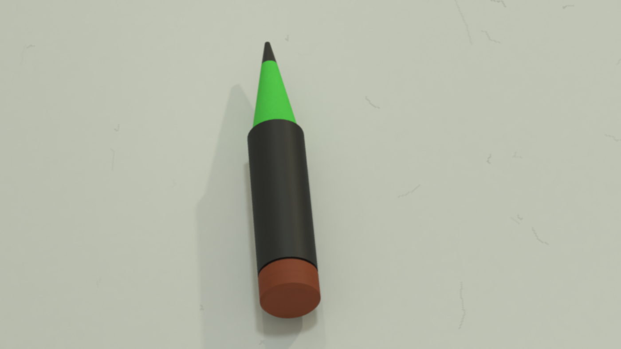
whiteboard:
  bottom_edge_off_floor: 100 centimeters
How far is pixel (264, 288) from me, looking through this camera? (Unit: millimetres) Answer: 512 millimetres
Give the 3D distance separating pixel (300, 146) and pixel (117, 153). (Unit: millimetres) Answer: 60 millimetres
